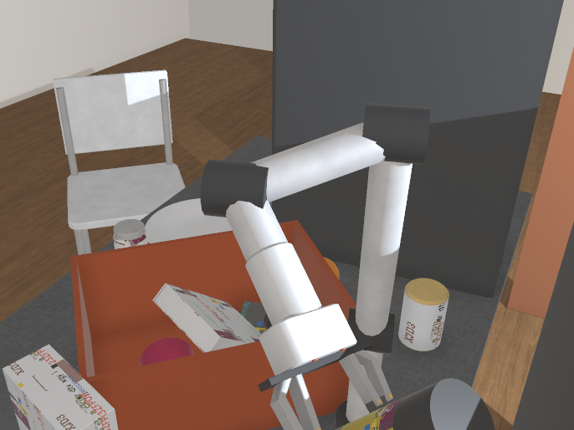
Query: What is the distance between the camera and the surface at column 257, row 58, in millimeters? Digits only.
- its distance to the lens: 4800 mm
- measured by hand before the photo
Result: 4800
